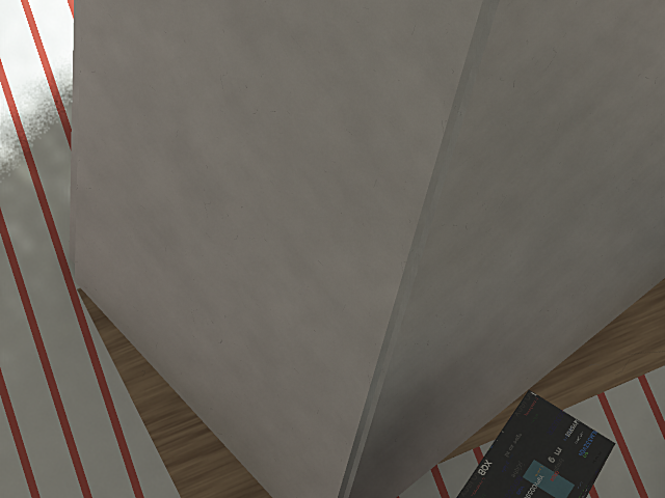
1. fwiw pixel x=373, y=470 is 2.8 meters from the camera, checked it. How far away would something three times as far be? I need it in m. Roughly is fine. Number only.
8.4
